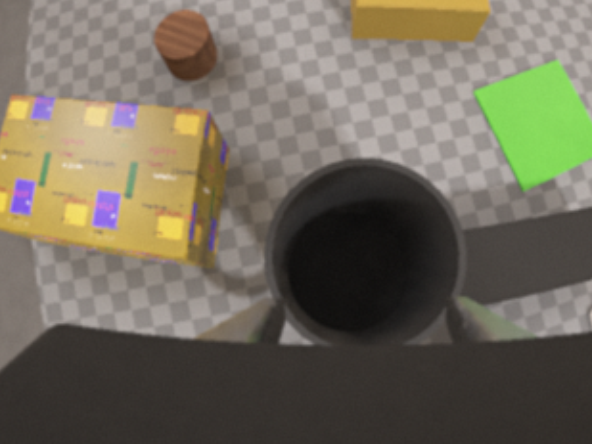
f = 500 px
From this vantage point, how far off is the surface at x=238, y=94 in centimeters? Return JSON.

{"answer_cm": 32}

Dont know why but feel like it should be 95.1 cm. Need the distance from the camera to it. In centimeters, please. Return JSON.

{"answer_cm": 32}

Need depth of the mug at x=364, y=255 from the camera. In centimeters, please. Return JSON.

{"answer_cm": 29.8}

